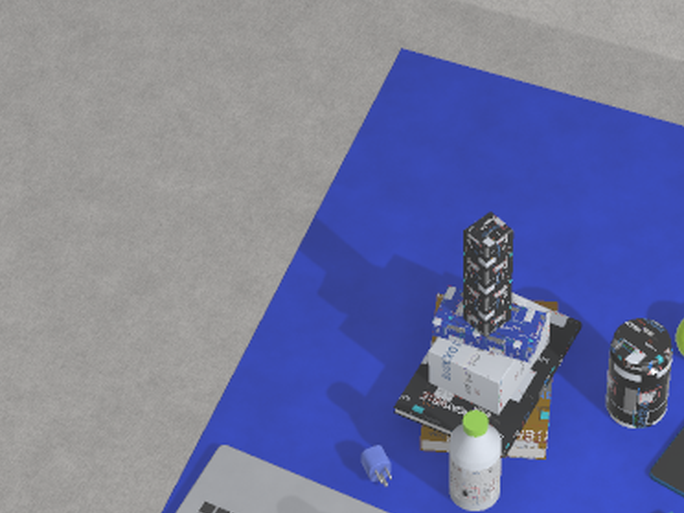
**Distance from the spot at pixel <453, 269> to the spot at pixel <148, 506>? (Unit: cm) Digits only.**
105

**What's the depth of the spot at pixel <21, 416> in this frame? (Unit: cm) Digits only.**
456

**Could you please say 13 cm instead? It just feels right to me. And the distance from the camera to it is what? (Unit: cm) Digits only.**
456

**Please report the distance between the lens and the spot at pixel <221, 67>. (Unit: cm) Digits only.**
503

